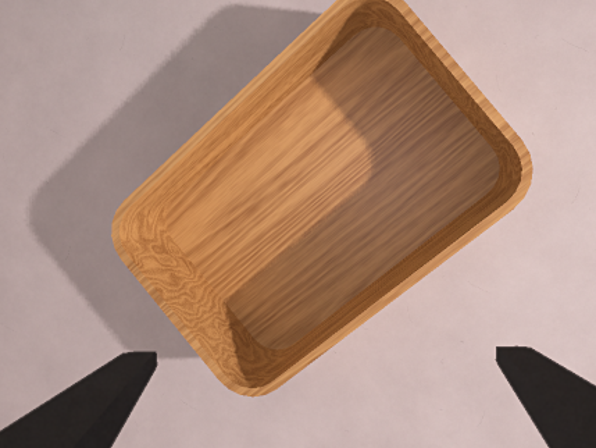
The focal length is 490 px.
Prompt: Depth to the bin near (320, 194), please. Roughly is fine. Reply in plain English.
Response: The distance from the camera to the bin near (320, 194) is 39 cm.

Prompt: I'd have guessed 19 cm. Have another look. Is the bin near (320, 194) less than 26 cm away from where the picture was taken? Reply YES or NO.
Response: NO

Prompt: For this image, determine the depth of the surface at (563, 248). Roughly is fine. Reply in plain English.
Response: Measured from the camera, the surface at (563, 248) is 36 cm away.

